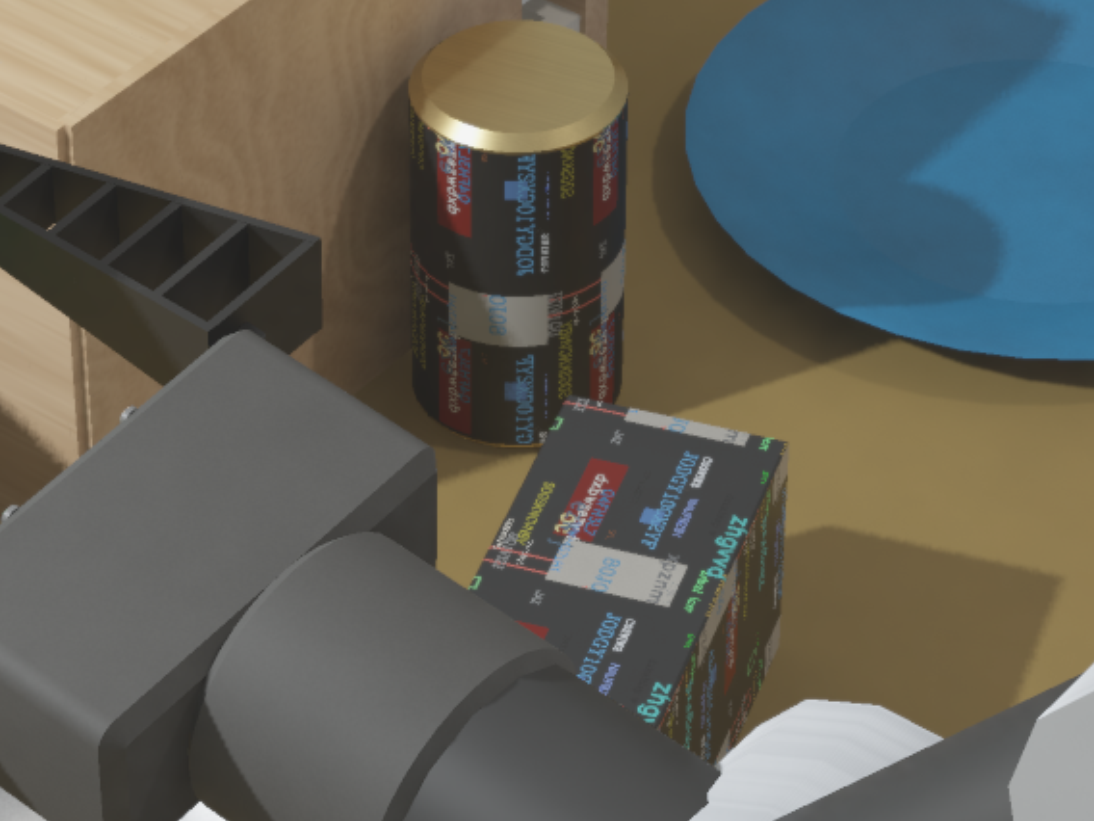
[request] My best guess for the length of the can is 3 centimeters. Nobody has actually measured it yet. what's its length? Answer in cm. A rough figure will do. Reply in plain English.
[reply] The overall length of the can works out to 13 centimeters.
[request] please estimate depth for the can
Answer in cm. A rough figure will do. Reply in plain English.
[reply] In camera coordinates, the can has a depth of 151 centimeters.
